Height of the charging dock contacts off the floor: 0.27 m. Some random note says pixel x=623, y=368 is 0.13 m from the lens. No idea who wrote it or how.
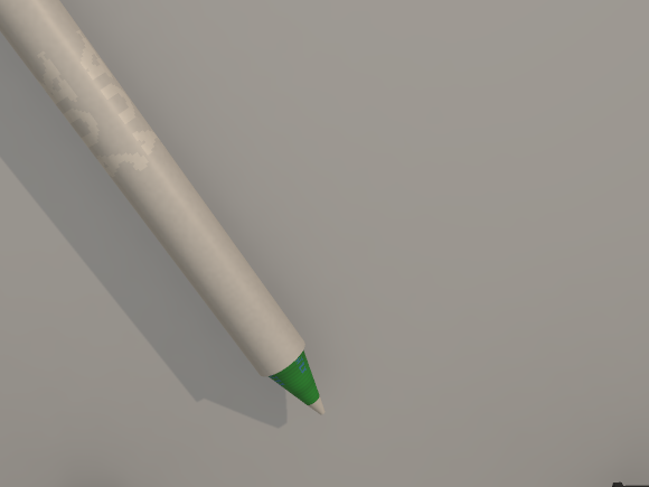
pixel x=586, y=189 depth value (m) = 0.109
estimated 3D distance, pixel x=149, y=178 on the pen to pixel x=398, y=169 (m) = 0.032
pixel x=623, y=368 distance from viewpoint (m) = 0.118
